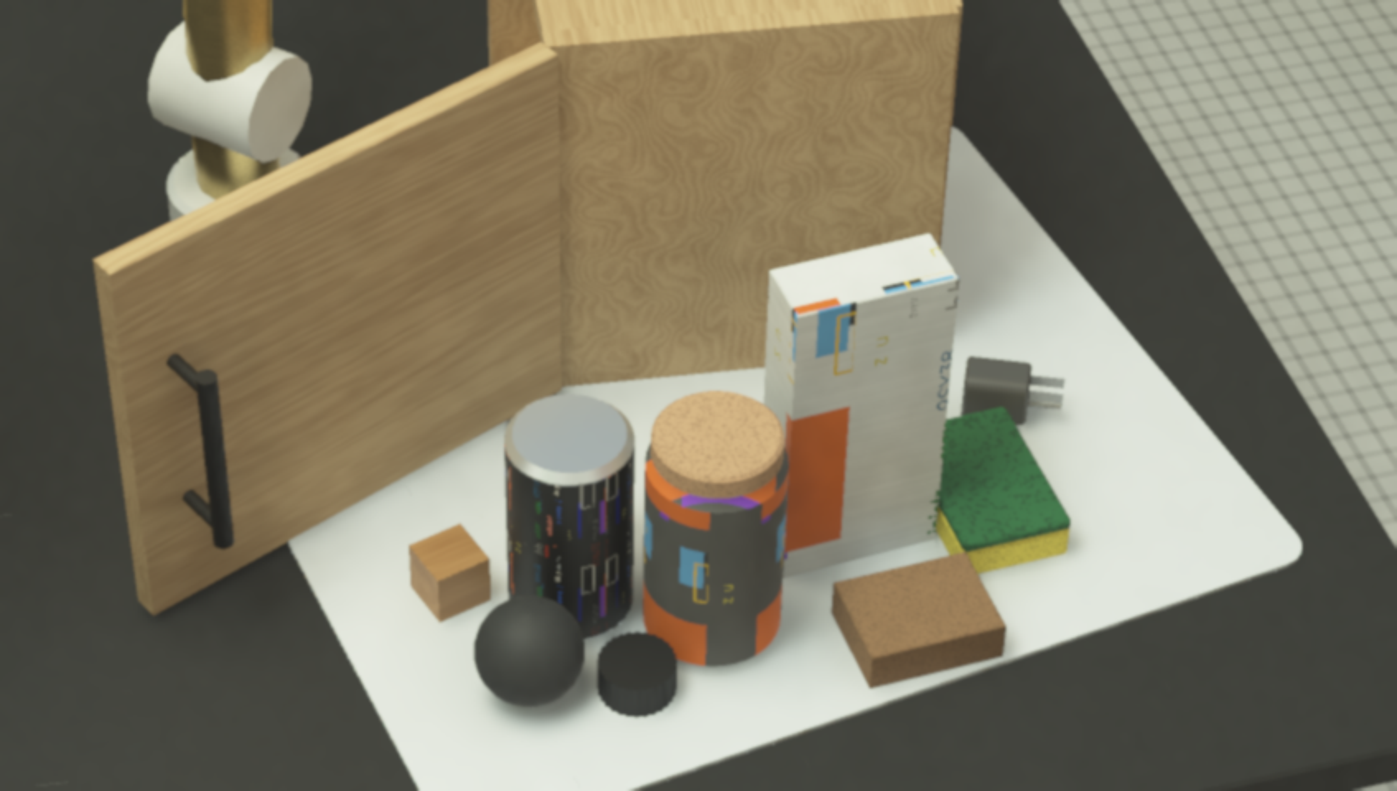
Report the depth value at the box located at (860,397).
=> 1.74 m
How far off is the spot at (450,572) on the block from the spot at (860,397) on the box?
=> 0.23 m
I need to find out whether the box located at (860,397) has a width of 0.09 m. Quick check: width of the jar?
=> 0.07 m
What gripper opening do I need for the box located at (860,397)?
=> 0.1 m
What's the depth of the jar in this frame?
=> 1.69 m
